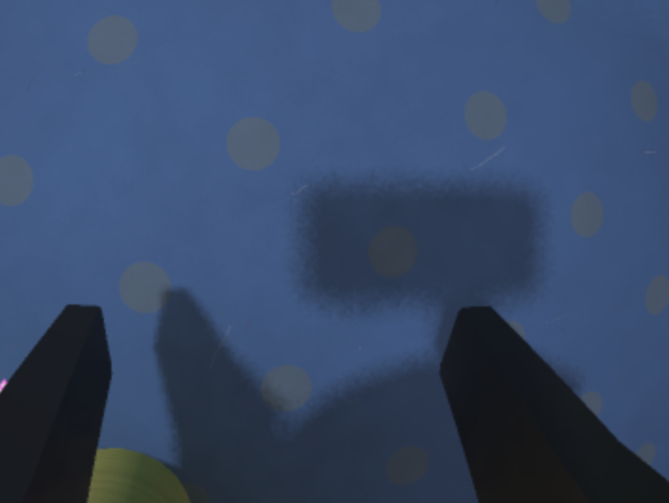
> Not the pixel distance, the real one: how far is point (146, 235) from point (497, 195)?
9.3cm.
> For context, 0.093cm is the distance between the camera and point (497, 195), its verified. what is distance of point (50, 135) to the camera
11.2cm.
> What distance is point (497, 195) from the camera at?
It looks closer to 13.7cm, so I'd double-check that 0.093cm.
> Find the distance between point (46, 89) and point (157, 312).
6.4cm.
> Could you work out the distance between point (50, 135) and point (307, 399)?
9.5cm.
